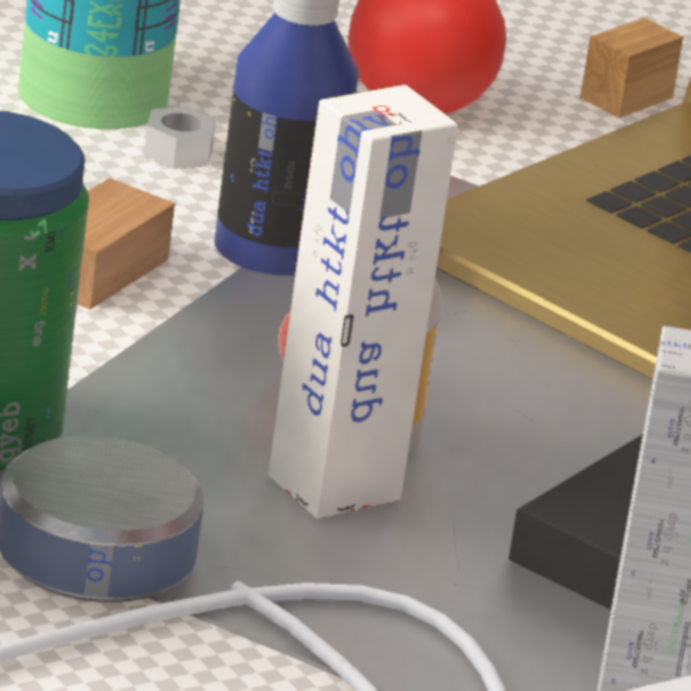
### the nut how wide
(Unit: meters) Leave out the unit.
0.03

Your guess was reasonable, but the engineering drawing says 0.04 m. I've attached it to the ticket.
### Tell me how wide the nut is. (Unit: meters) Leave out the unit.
0.04

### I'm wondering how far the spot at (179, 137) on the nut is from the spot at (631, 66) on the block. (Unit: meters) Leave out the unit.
0.31

